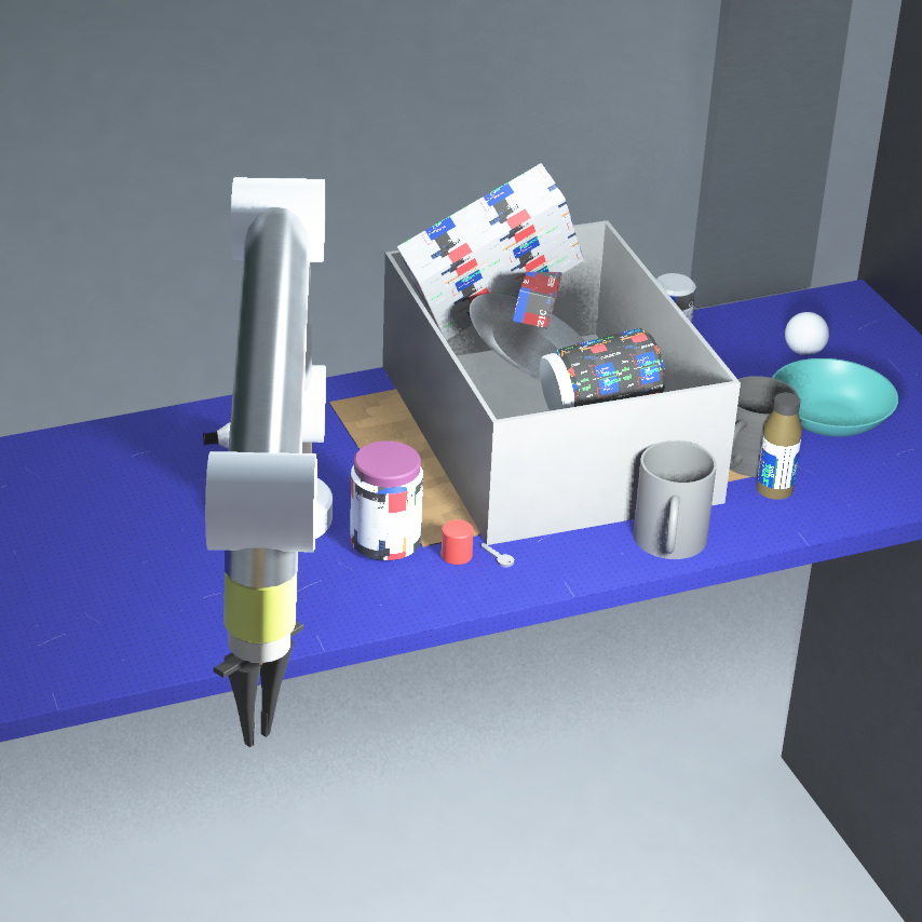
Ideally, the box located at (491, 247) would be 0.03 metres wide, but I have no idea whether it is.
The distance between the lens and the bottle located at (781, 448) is 2.65 metres.
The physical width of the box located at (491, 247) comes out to 0.2 metres.
